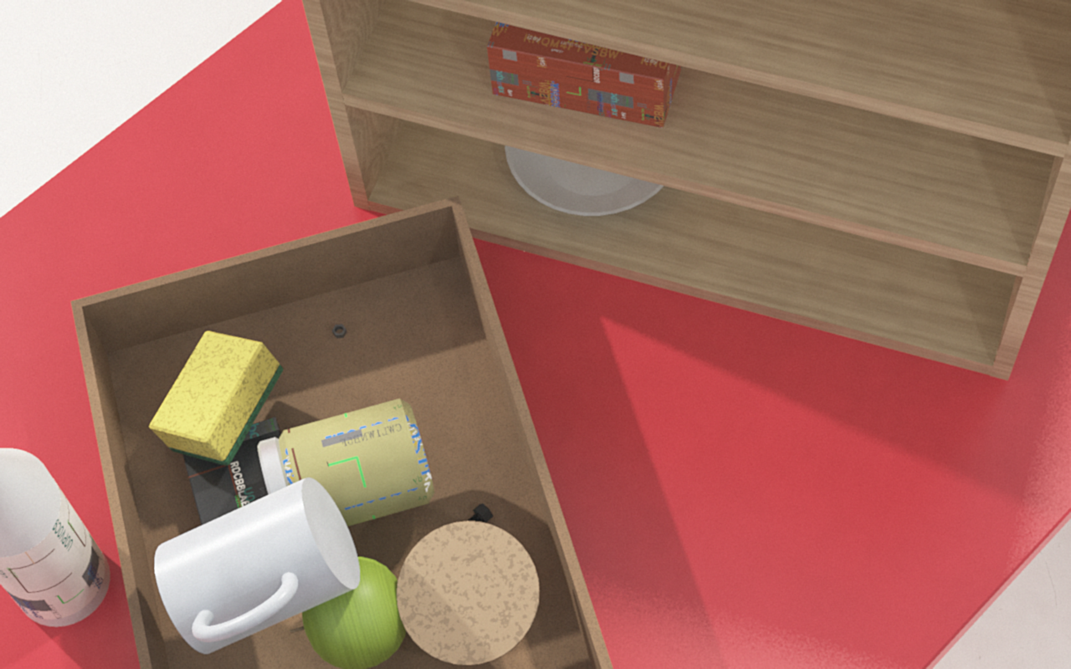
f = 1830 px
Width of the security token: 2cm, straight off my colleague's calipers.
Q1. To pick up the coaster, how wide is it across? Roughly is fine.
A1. 10cm

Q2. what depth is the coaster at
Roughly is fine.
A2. 124cm

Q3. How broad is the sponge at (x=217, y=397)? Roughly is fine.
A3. 6cm

